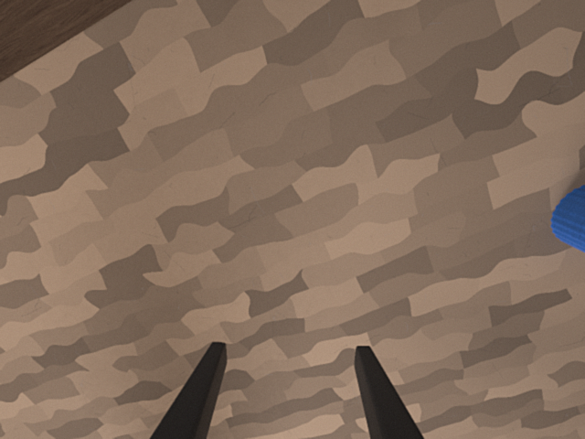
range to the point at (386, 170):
18.6 cm
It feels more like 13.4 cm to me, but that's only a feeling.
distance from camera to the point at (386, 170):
18.6 cm
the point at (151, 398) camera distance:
26.8 cm
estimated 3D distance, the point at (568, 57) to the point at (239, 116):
19 cm
